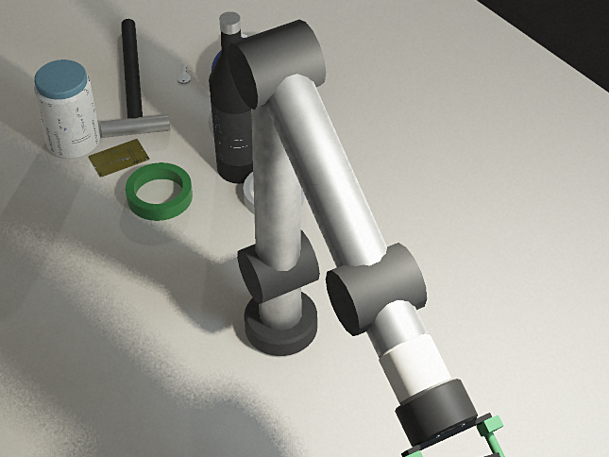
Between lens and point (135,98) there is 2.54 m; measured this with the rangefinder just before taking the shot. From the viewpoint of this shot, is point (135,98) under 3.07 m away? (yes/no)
Yes.
